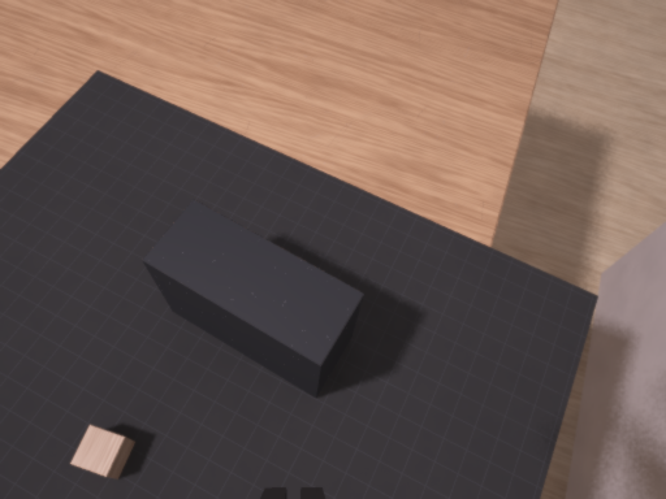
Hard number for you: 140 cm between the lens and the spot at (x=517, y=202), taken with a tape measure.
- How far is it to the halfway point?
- 70 cm.
